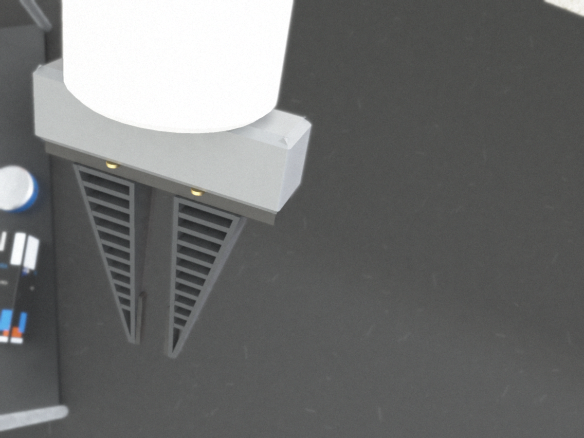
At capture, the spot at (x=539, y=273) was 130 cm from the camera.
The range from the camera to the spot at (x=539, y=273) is 130 cm.
